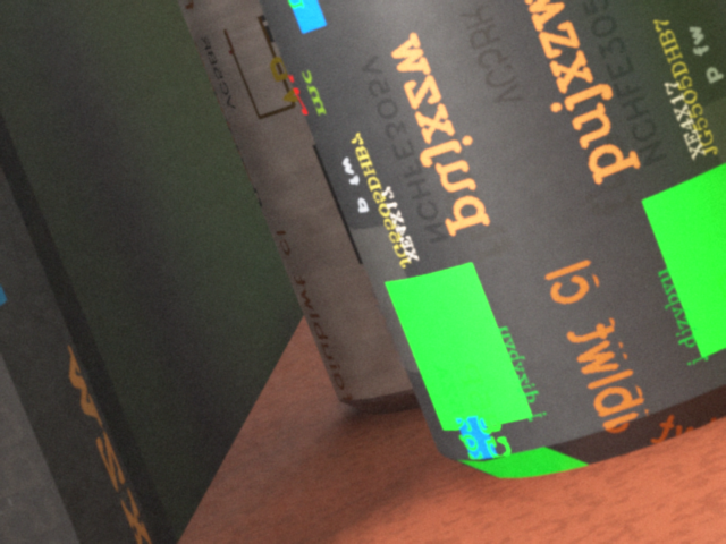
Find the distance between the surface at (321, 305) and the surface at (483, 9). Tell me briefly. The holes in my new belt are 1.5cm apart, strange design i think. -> About 14.4cm.
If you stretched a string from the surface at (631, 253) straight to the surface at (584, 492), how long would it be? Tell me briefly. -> Estimated: 3.7cm.
